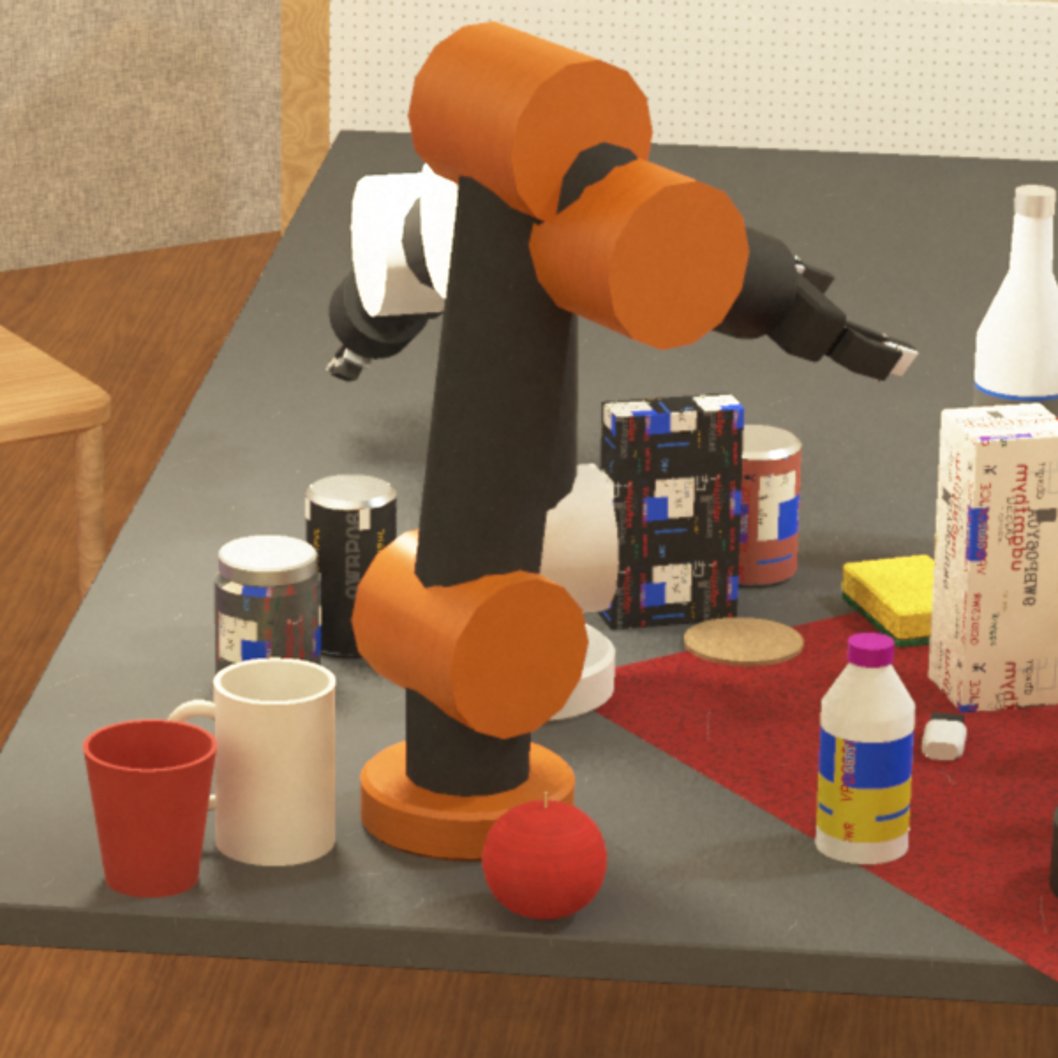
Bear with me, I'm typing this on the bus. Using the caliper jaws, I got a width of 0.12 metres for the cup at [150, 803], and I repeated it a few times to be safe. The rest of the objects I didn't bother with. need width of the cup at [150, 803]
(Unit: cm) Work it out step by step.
Physical size = 12.0 cm (given)
There's nothing to calculate: the width is 12.0 cm.
